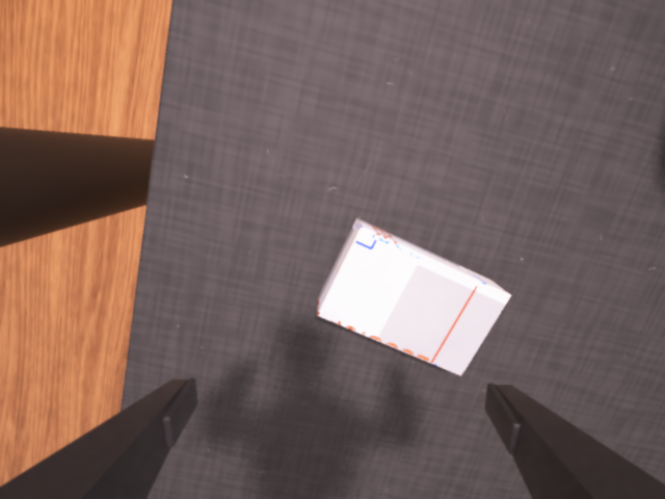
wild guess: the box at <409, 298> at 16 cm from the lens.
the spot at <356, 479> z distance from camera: 26.8 cm
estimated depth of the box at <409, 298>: 20.4 cm
